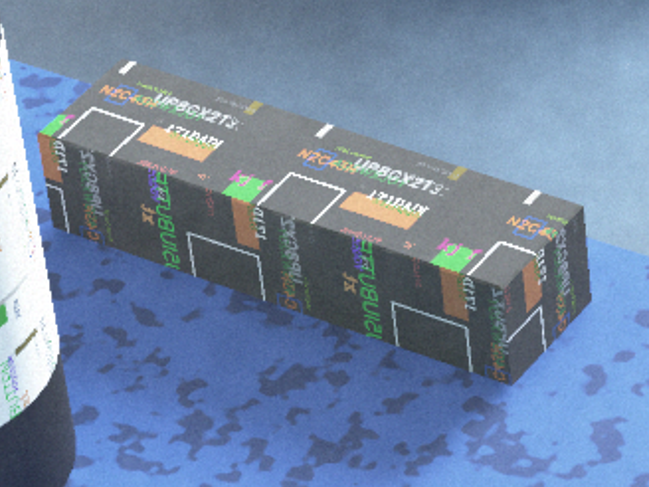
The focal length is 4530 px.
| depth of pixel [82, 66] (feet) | 9 |
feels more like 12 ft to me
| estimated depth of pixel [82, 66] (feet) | 9 |
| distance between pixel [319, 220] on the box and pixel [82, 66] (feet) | 4 |
